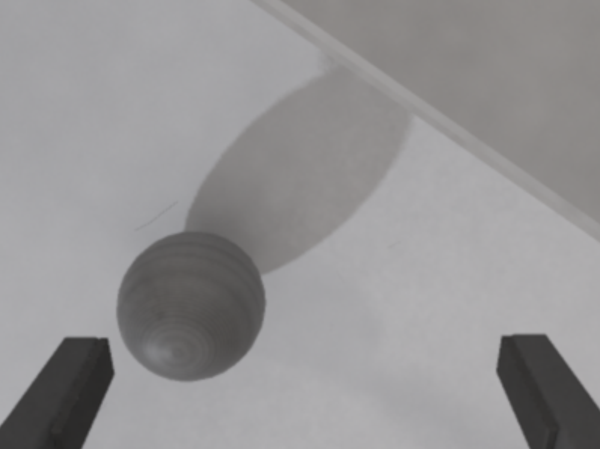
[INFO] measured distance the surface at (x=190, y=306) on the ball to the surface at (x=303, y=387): 0.08m.
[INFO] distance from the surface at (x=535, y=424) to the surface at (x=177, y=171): 0.116m.
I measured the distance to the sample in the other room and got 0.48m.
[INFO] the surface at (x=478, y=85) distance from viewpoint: 1.03m.
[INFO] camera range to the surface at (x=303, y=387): 0.208m.
